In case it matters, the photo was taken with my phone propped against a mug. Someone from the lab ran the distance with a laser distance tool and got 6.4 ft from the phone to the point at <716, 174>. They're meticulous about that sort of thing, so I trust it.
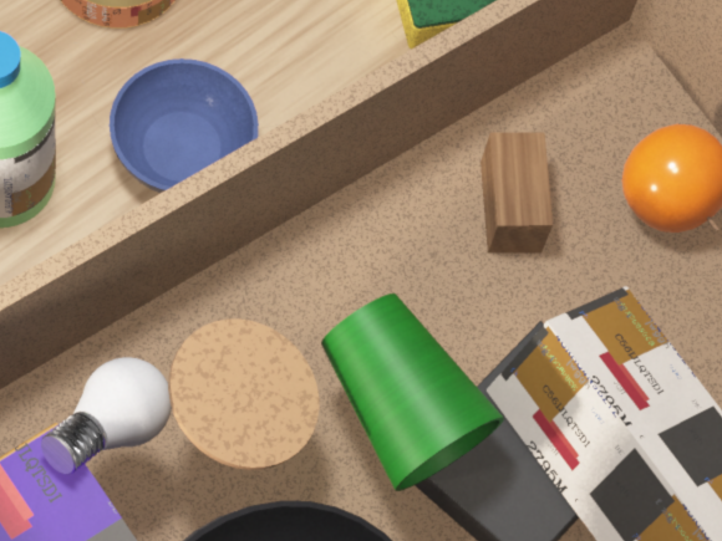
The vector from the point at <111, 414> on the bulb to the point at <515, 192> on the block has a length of 1.2 ft.
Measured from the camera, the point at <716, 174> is 6.4 ft away.
